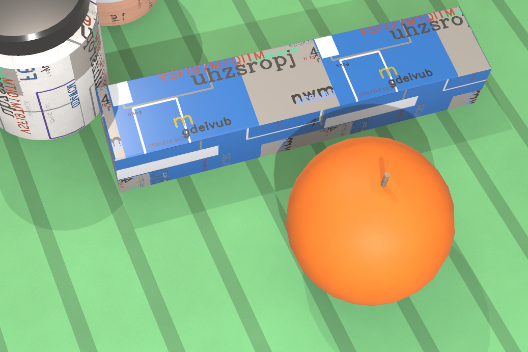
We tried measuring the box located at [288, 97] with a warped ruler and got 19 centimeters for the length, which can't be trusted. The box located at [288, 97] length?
21.2 centimeters
